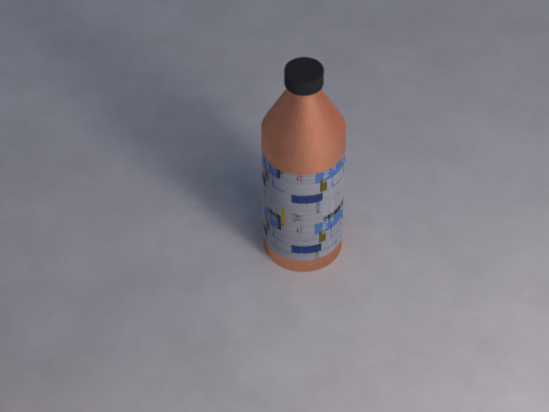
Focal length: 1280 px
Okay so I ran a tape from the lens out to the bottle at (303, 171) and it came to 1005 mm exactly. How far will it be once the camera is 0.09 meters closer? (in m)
0.915
